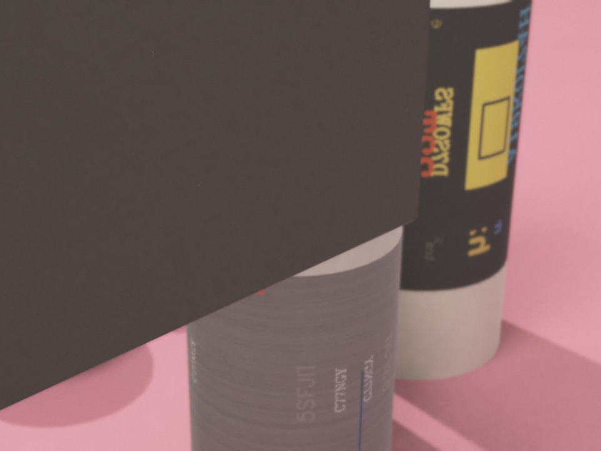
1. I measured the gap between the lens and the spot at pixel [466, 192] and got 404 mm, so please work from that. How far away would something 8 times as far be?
3232 mm
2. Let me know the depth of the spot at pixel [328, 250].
227 mm
